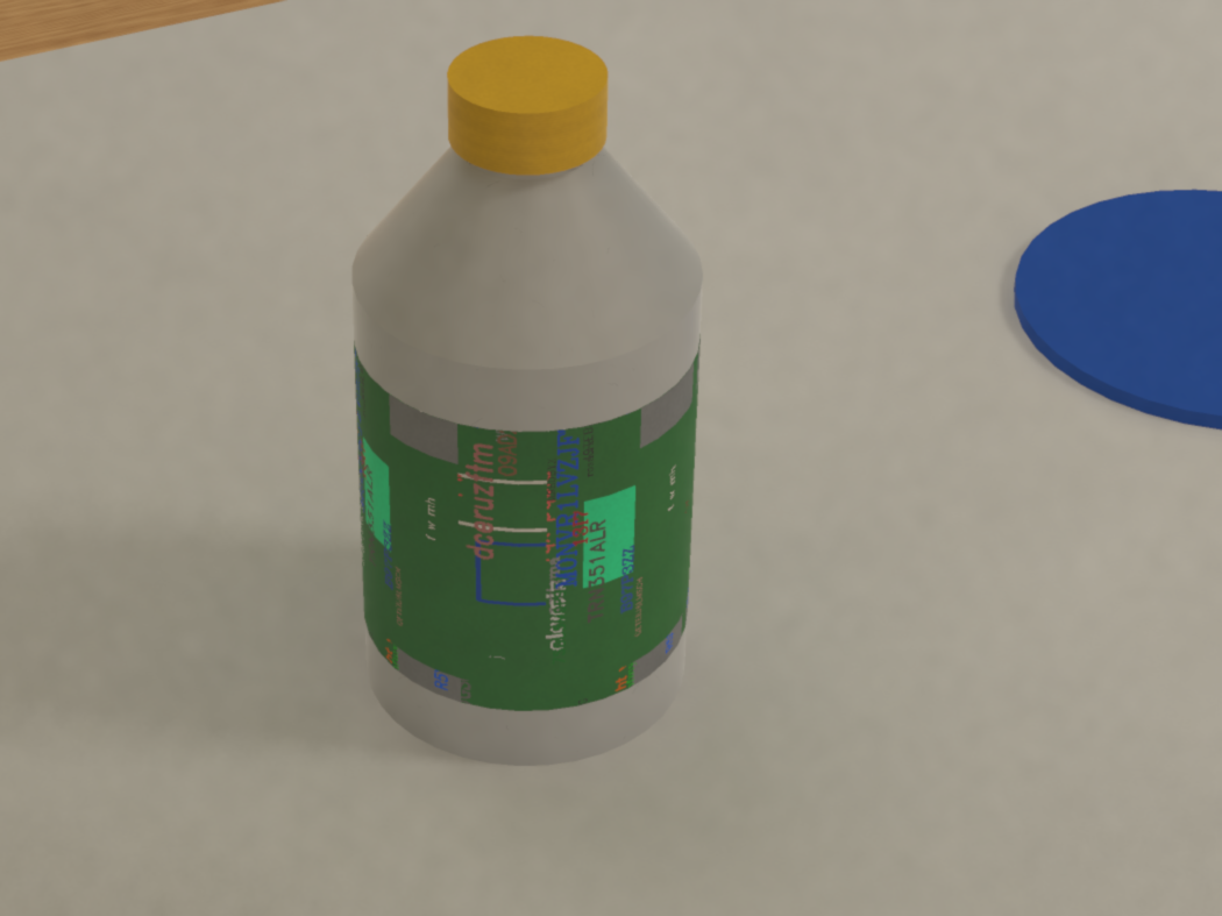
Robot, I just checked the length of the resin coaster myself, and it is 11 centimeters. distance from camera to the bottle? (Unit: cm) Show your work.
True size ≈ 15.0 cm
Edge pixels: (527, 36), (527, 765)
Apparent size = 765 − 36 = 729 px
Focal length ≈ 2890 px
Depth = focal length × true size ÷ apparent size = 2890 × 15.0 ÷ 729 = 59.5 cm
